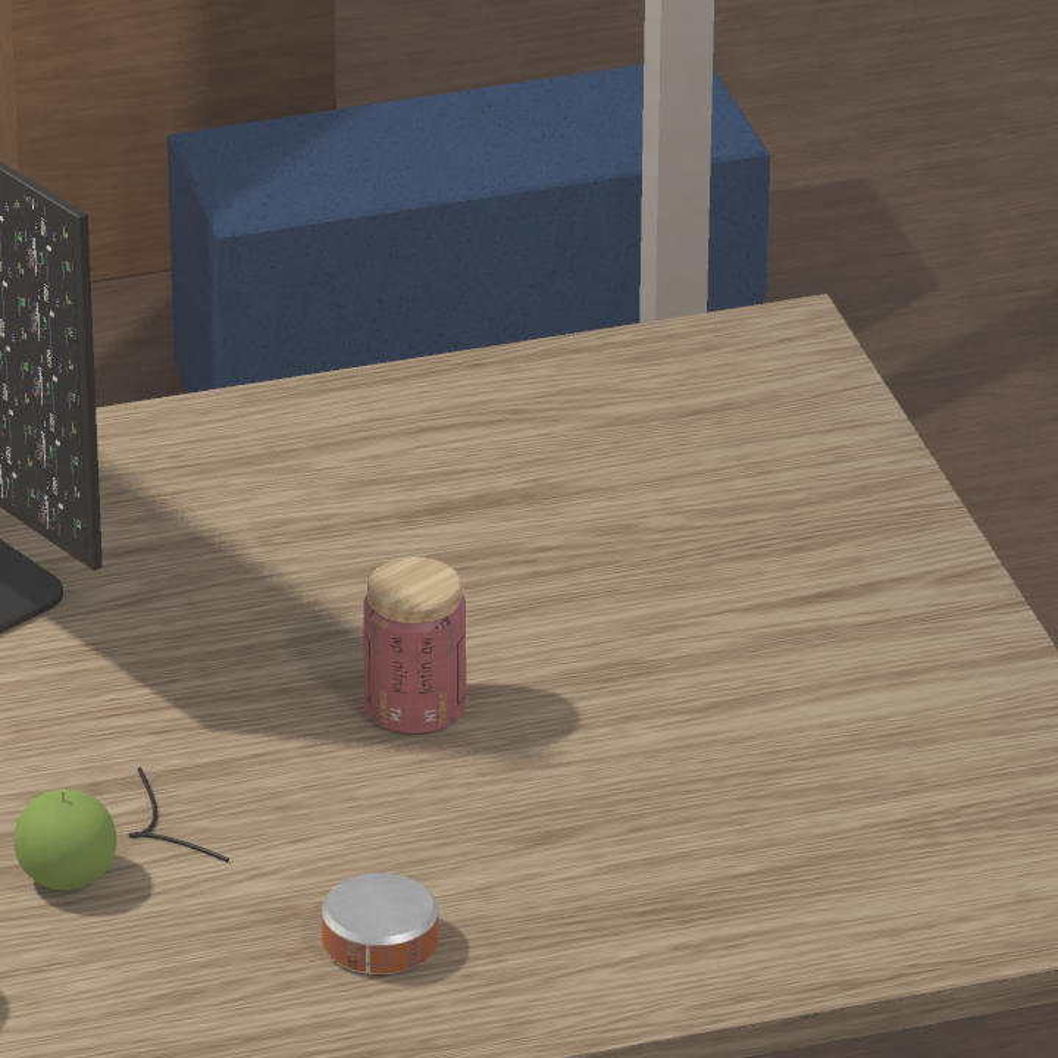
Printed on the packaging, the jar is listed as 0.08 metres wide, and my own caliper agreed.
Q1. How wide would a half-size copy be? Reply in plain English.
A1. That comes to 0.04 metres.

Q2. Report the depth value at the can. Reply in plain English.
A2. The depth of the can is 4.72 metres.

